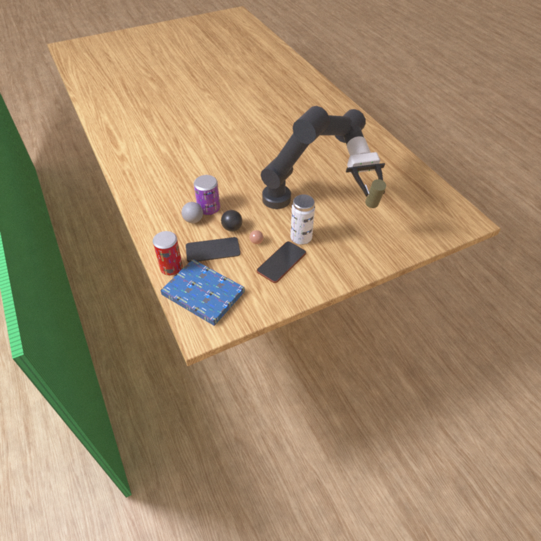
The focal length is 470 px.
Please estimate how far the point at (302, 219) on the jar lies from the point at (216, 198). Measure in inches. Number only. 12
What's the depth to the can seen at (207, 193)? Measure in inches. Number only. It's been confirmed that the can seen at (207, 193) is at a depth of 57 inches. 57
